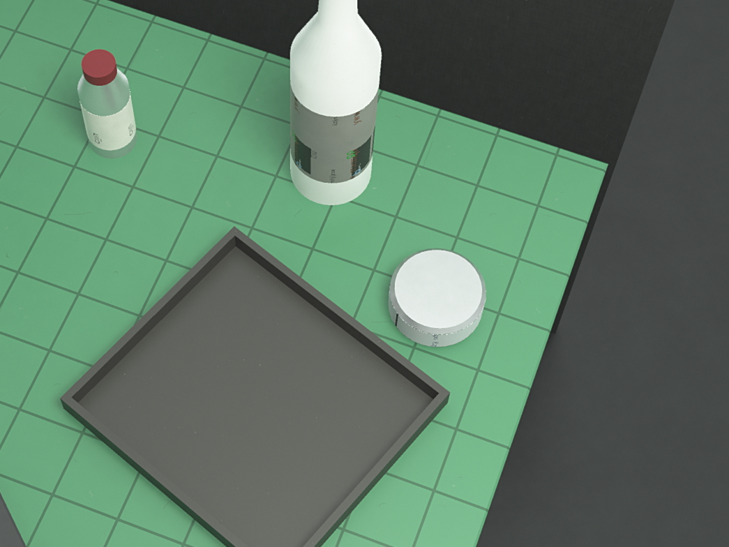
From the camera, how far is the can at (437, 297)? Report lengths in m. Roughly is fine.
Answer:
1.4 m.
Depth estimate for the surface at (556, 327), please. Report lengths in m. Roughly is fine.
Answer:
2.4 m.
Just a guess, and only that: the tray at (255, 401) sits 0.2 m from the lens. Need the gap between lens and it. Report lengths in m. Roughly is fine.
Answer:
1.3 m.
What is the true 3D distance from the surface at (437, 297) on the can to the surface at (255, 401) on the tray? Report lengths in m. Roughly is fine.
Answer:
0.2 m.
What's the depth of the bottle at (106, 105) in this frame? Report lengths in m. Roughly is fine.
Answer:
1.4 m.
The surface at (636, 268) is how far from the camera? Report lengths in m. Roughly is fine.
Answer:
2.5 m.
